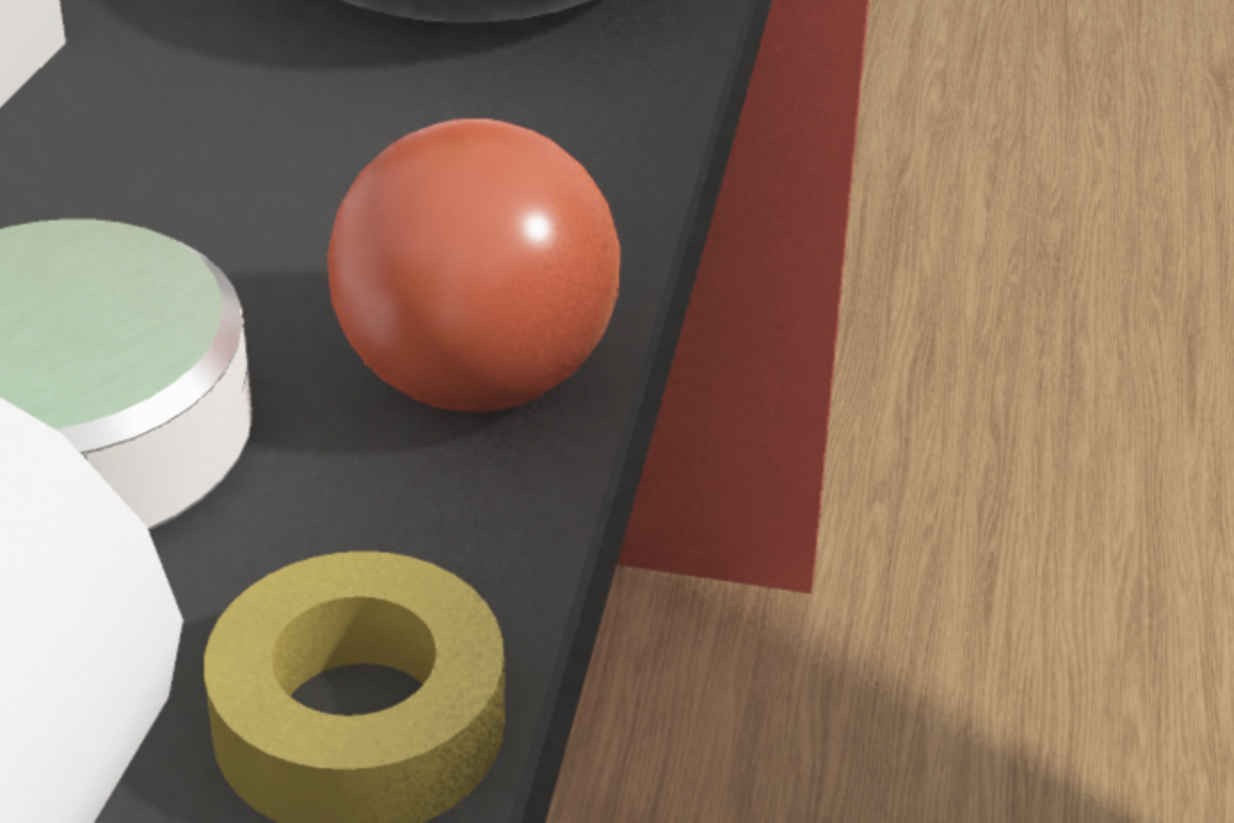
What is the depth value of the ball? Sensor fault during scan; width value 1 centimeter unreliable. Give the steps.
Real size ≈ 6.5 cm
Edge pixels: (371, 367), (577, 161)
Size in pixels = √((577 - 371)² + (367 - 161)²) = 291 px
Focal length ≈ 2270 px
Distance = focal length × real size / size in pixels = 2270 × 6.5 / 291 = 50.7 cm
